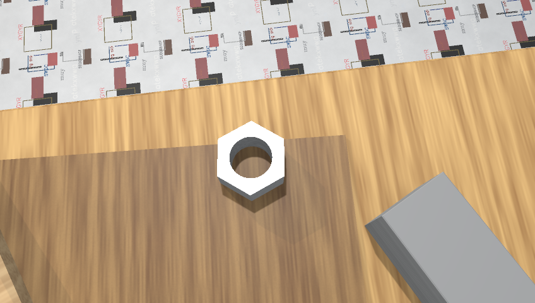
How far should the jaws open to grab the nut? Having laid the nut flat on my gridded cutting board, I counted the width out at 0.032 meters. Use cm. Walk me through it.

Physical span = 3.2 cm (given)
So the width is 3.2 cm.
